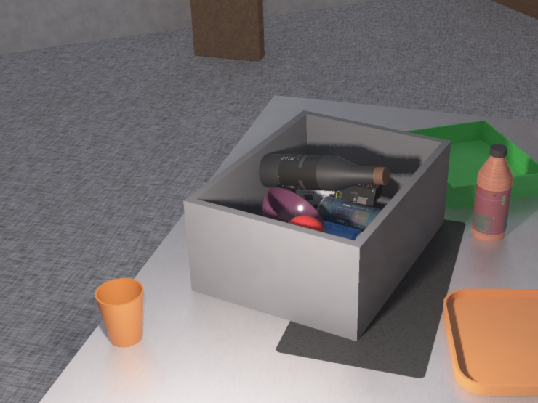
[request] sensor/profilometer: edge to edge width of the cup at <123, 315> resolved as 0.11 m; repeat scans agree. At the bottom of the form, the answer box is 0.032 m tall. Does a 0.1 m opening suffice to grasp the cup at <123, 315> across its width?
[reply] No.
